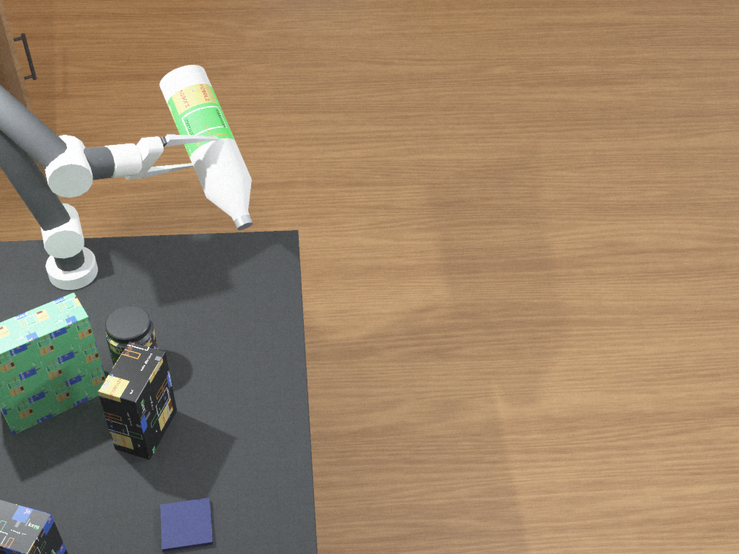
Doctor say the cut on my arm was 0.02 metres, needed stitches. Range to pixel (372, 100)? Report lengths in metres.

The distance from the camera to pixel (372, 100) is 3.2 metres.

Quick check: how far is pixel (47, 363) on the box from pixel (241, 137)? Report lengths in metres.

Measured point to point, pixel (47, 363) on the box and pixel (241, 137) are 1.7 metres apart.

